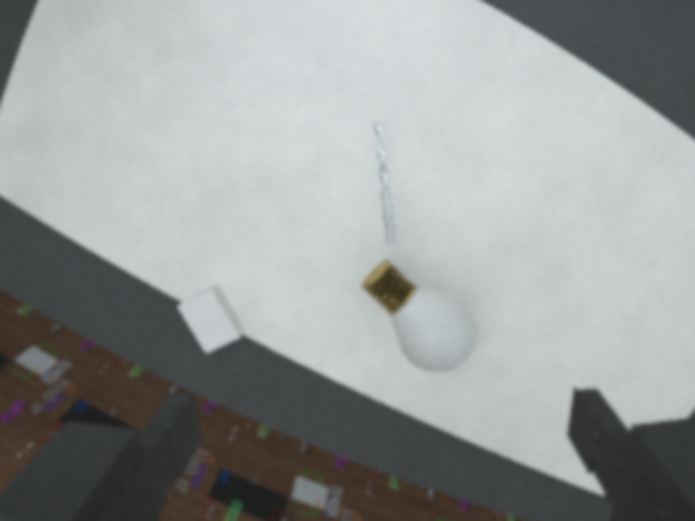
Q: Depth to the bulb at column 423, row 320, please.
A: 334 mm
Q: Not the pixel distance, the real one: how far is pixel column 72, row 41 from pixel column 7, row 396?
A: 560 mm
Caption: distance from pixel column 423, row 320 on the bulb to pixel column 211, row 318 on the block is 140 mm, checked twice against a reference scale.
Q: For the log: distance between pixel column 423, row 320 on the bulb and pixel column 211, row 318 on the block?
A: 140 mm
